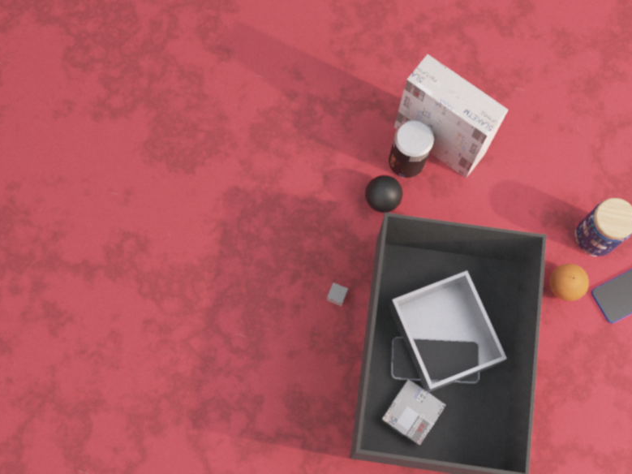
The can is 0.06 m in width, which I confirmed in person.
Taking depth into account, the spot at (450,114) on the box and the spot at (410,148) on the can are 0.1 m apart.
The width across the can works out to 0.06 m.
